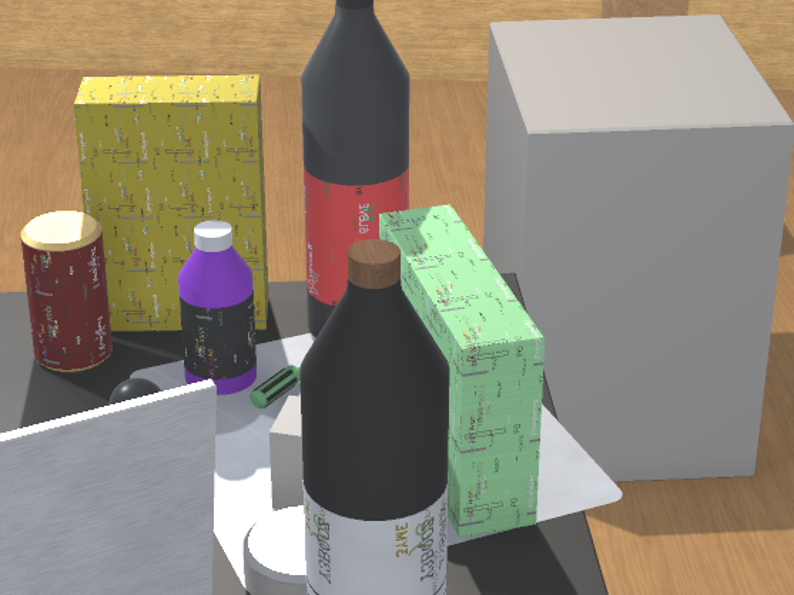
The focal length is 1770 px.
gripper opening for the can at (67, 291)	0.06 m.
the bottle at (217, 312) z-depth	1.41 m.
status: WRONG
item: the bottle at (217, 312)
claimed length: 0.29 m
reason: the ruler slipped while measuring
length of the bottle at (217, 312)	0.14 m.
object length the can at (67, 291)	0.13 m.
